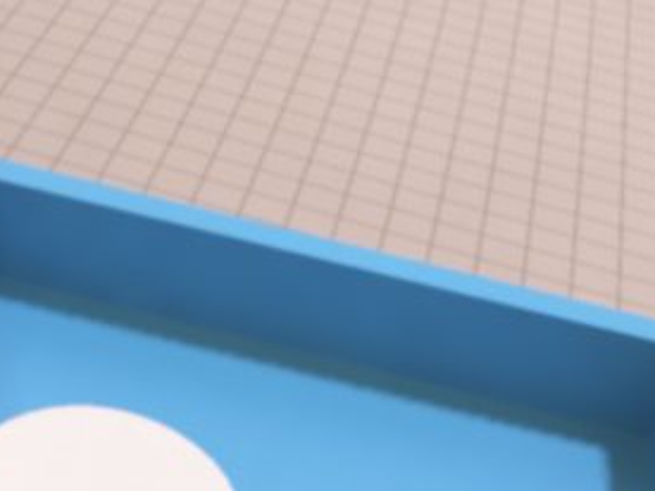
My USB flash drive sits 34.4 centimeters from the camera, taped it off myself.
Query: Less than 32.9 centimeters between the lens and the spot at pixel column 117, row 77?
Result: Nope.
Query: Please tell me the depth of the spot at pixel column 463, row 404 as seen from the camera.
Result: 31.7 centimeters.
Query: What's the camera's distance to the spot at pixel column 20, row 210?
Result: 30.5 centimeters.
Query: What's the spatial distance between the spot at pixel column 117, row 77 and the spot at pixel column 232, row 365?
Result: 11.9 centimeters.
